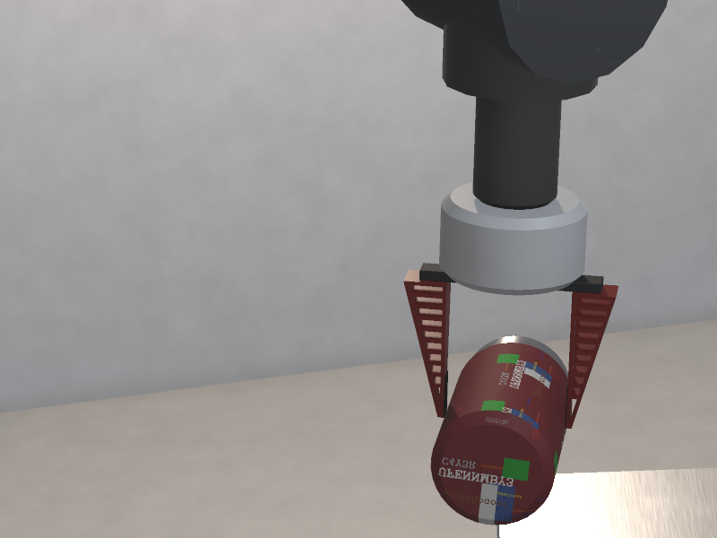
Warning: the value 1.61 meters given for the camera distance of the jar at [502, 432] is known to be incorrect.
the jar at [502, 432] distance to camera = 1.37 meters
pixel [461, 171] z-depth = 4.01 meters
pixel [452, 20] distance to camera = 1.33 meters
